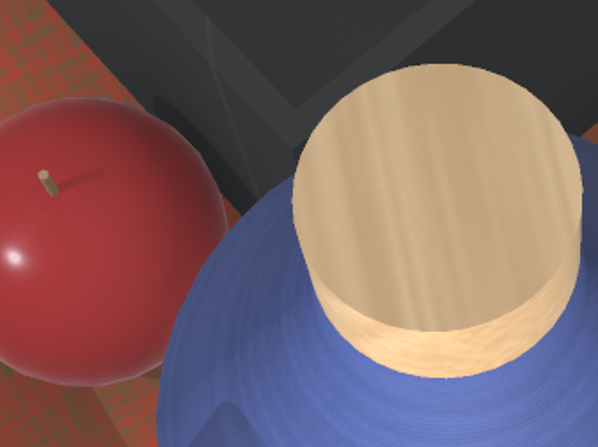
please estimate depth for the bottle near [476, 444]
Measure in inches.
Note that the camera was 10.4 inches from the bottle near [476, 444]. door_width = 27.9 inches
It's 10.4 inches.
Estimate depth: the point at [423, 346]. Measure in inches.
The depth is 9.4 inches.
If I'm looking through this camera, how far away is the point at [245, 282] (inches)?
11.8 inches.
